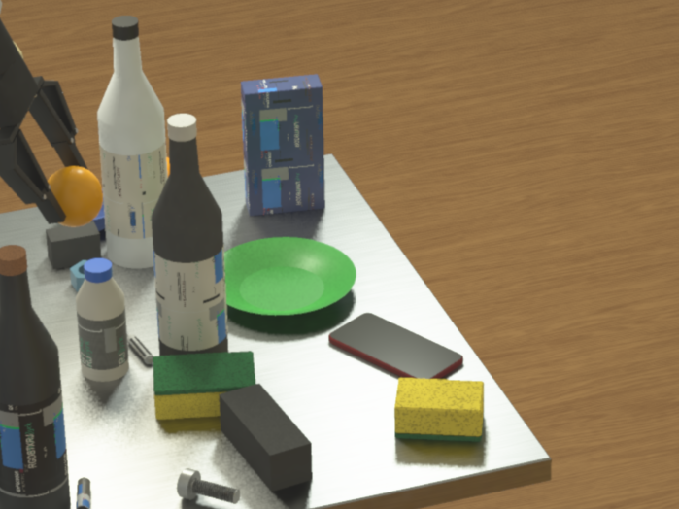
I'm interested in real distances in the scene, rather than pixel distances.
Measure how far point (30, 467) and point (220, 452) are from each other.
It's about 24 cm.
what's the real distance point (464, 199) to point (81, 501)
It's about 200 cm.
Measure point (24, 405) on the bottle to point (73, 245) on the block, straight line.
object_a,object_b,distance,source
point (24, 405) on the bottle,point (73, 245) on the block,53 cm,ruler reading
53 cm
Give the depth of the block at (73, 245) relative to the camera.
The camera is 314 cm from the block at (73, 245).
